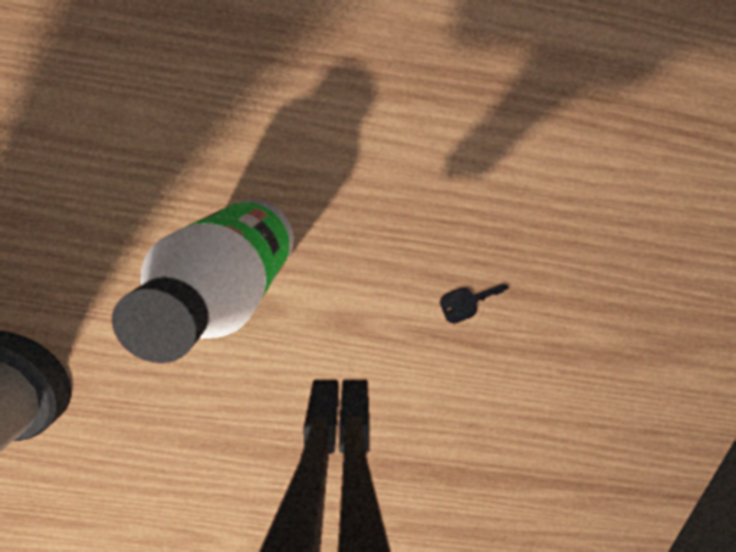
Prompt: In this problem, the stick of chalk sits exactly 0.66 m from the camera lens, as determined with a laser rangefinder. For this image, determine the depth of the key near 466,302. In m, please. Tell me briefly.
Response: About 0.284 m.

